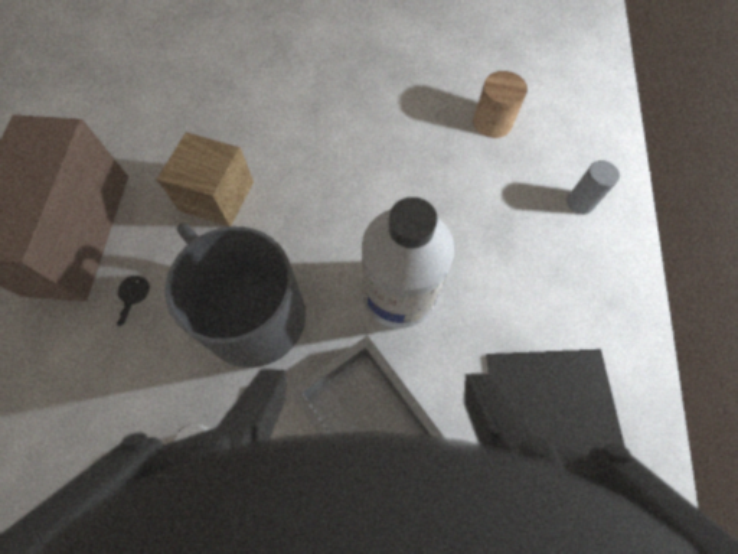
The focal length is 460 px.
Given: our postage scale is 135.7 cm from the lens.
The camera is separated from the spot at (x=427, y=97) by 48.8 cm.
